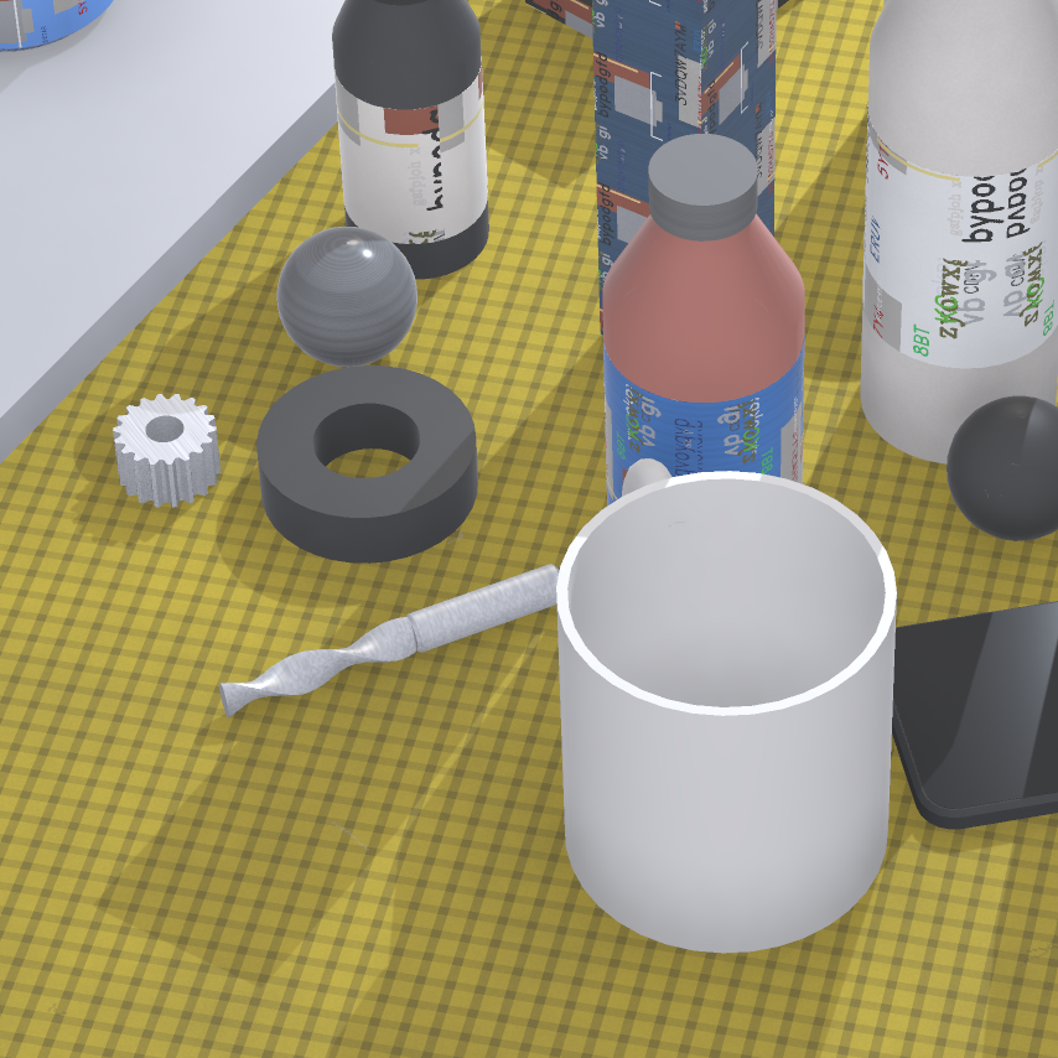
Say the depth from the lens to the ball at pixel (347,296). 1.46 metres
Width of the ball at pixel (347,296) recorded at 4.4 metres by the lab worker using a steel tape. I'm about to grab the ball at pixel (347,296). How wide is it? Roughly 0.04 metres. The 4.4 metres figure must have the wrong number or unit.
